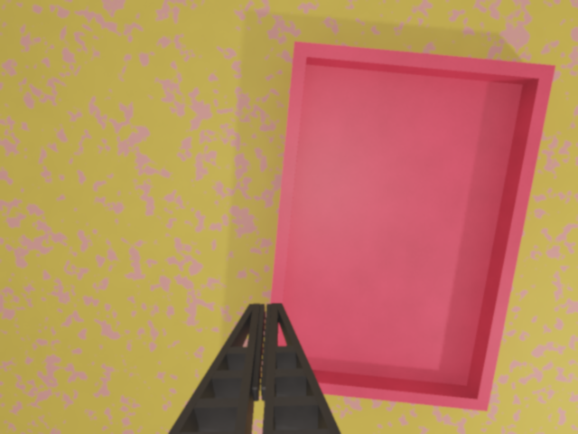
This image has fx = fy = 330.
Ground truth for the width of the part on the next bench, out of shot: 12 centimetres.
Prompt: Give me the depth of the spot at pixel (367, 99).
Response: ~19 centimetres.

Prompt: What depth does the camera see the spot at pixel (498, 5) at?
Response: ~18.4 centimetres.

